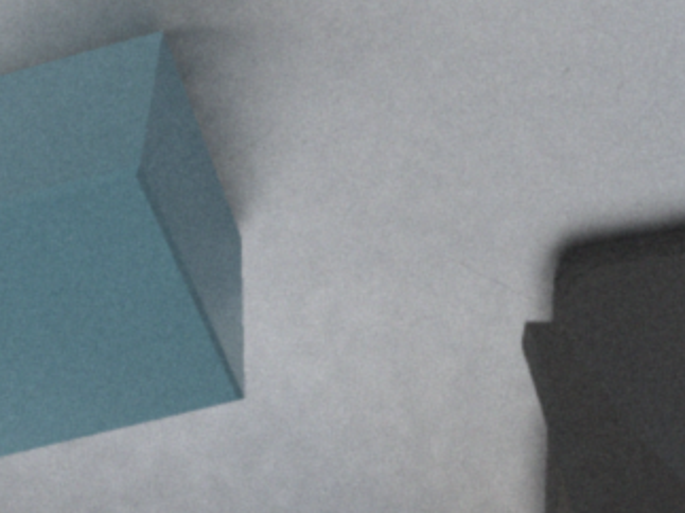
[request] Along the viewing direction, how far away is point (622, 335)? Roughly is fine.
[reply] 24 cm
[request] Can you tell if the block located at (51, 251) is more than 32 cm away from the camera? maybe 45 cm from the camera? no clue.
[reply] no
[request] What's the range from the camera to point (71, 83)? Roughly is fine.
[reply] 16 cm
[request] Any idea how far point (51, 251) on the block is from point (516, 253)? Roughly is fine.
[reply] 13 cm
